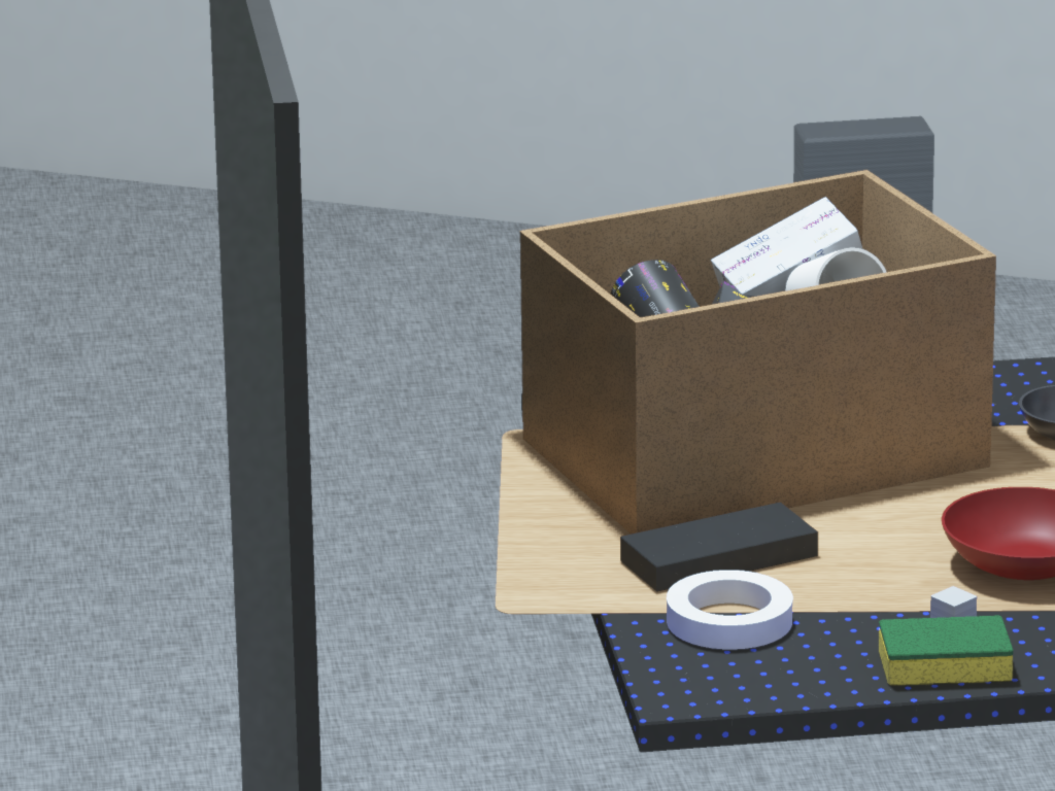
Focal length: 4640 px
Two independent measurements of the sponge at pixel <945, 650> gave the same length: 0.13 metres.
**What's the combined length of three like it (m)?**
0.39

